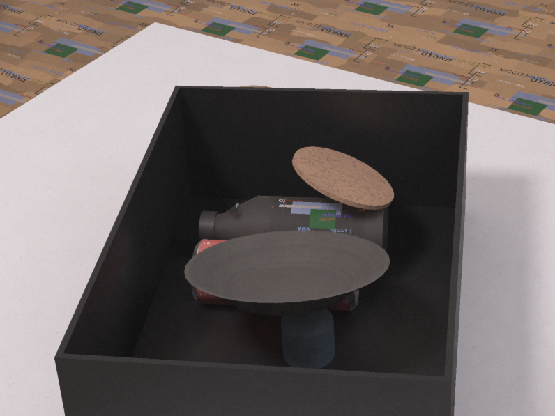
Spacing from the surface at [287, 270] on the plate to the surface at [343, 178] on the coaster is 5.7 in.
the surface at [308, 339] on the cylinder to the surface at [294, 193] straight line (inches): 12.7
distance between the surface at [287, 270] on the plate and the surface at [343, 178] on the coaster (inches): 5.7
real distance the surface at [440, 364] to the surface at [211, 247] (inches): 10.6
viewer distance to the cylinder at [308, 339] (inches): 53.4
